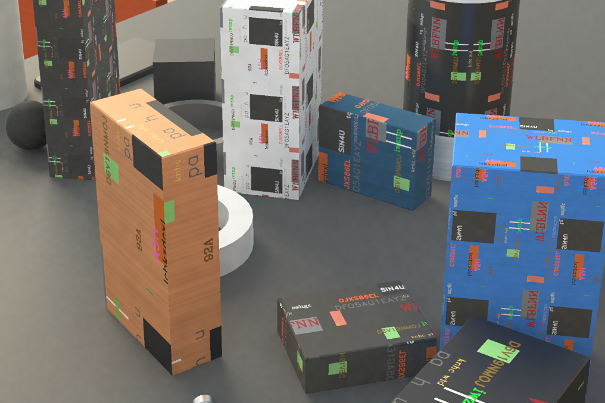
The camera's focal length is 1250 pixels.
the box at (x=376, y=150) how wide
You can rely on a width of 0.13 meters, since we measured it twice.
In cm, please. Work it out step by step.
True size = 13.0 cm (from the question)
So the width is 13.0 cm.
